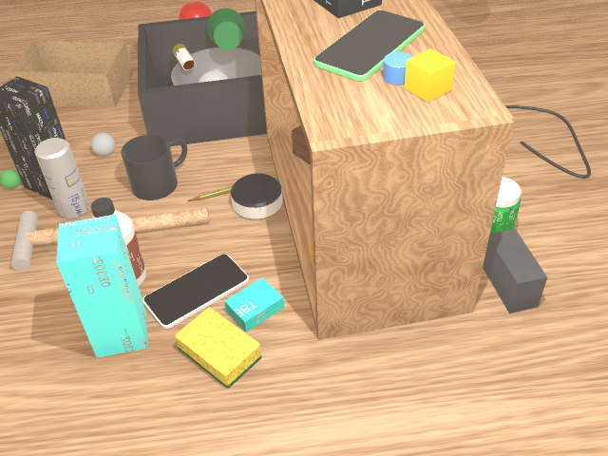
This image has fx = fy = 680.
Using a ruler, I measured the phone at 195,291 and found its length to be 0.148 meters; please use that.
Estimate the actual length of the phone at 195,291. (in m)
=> 0.148 metres
